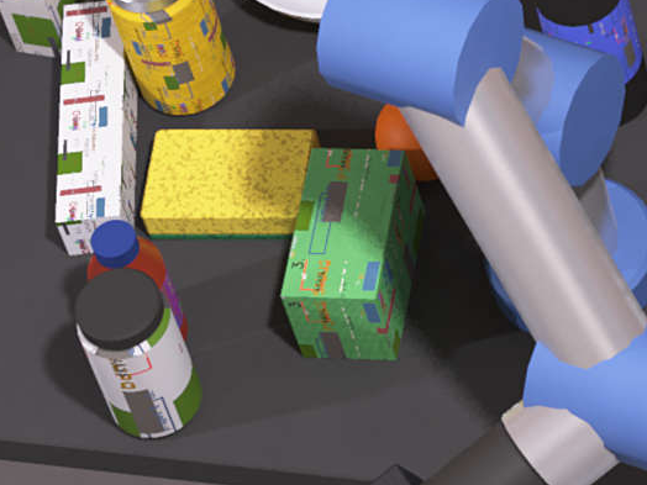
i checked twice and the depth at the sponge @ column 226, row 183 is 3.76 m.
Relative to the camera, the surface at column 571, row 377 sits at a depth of 3.39 m.
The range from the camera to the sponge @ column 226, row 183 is 3.76 m.
